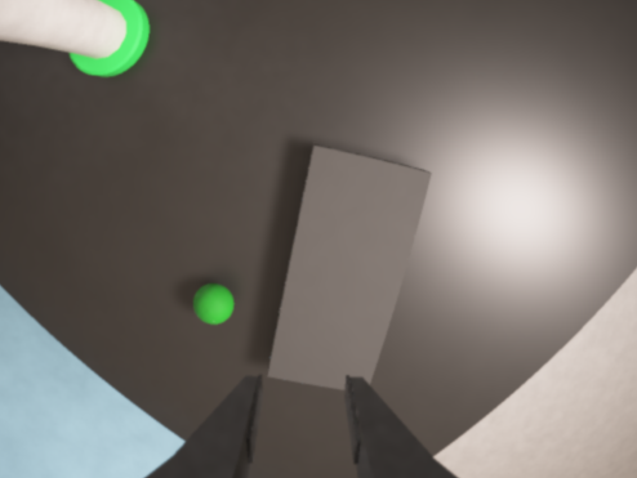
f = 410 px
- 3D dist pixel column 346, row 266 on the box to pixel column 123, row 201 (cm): 25
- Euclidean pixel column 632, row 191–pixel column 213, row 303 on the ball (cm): 51
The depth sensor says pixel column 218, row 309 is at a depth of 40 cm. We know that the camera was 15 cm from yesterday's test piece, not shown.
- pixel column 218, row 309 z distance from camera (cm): 40
